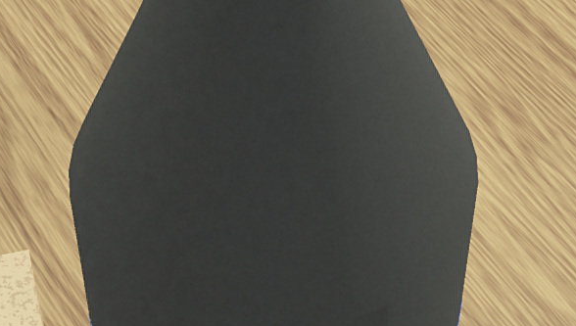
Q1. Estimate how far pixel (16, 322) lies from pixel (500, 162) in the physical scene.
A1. ~18.5 cm

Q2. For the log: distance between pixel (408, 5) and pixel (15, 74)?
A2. It comes to 15.4 cm.

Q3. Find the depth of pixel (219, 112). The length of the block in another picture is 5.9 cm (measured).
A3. 23.8 cm or so.

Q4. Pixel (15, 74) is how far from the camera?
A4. Estimated at 56 cm.

